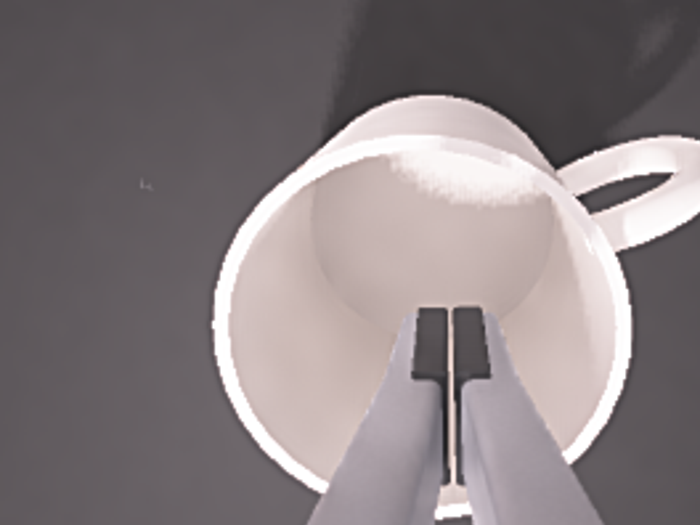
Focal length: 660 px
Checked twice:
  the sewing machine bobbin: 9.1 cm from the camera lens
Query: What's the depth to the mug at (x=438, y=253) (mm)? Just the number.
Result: 231
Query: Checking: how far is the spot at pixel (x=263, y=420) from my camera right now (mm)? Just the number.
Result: 159
